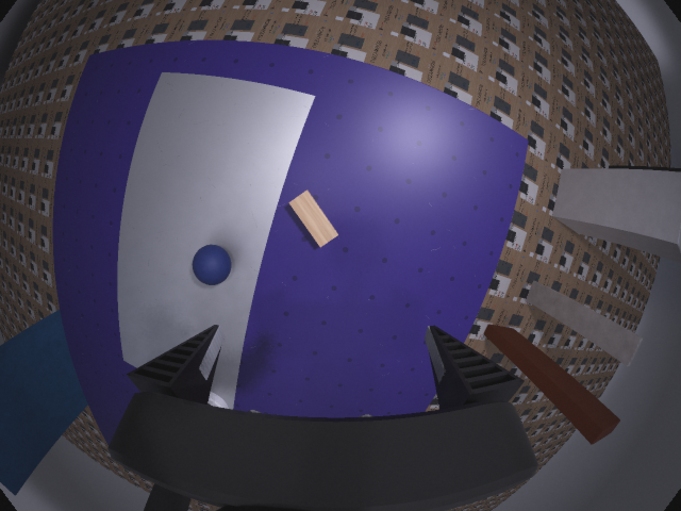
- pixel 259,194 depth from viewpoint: 33.6 centimeters
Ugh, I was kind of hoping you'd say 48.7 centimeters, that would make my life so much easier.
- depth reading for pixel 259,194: 33.6 centimeters
